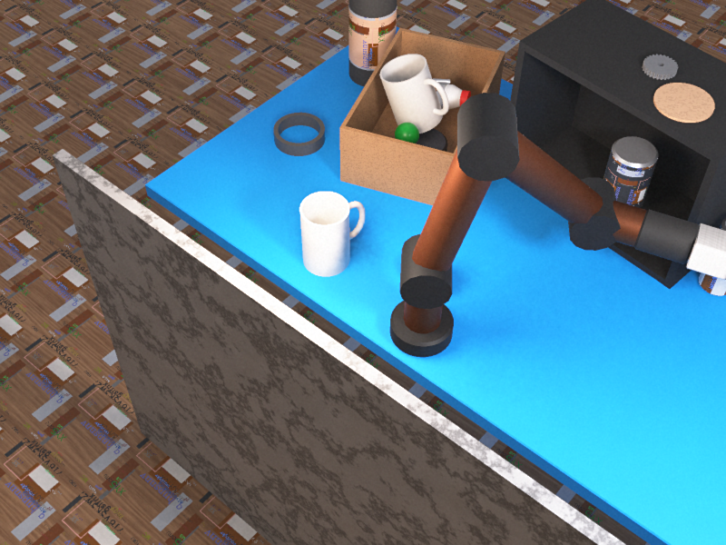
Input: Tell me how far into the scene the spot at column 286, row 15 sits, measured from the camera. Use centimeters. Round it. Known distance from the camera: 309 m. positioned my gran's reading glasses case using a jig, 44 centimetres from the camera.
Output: About 309 centimetres, going by the photo. Is 309 m a typo?
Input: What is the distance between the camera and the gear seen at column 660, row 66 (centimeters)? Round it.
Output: About 140 centimetres.
